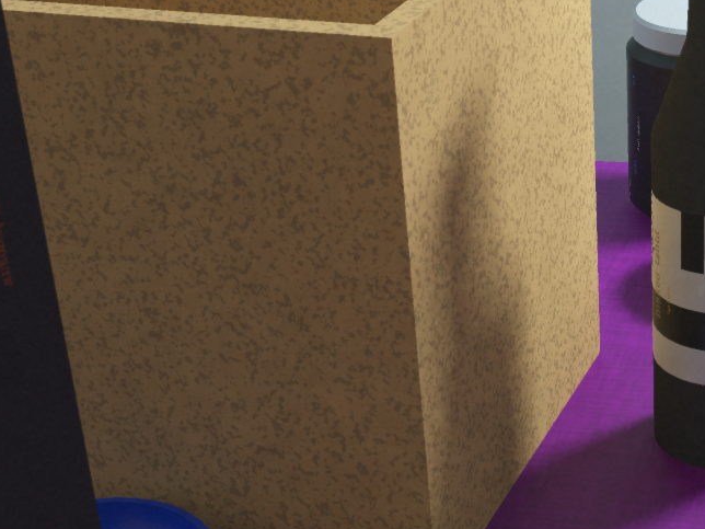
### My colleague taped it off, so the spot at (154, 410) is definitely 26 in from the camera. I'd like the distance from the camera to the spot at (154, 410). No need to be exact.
26 in.

